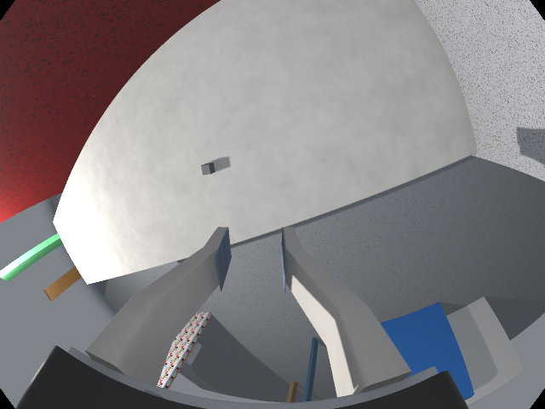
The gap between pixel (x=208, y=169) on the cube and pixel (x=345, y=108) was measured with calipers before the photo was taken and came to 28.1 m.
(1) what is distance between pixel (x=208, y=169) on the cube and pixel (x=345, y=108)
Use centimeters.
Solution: About 28.1 cm, going by the photo. Is 28.1 m a typo?
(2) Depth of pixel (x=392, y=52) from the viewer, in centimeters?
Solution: About 24.9 cm from the camera.
